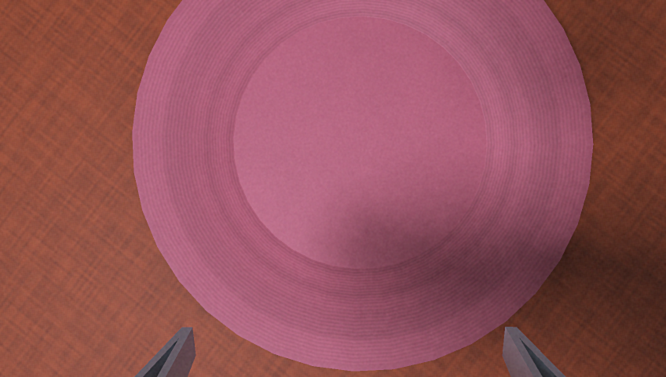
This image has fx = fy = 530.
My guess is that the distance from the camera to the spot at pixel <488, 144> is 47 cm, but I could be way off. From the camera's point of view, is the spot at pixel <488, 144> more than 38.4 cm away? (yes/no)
No.
